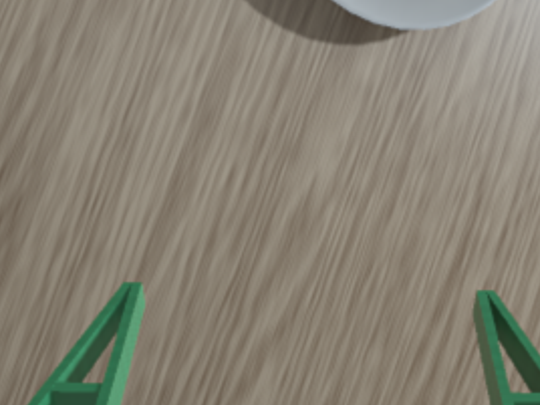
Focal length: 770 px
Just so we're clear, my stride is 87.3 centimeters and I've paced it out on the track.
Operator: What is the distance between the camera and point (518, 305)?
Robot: 38.7 centimeters
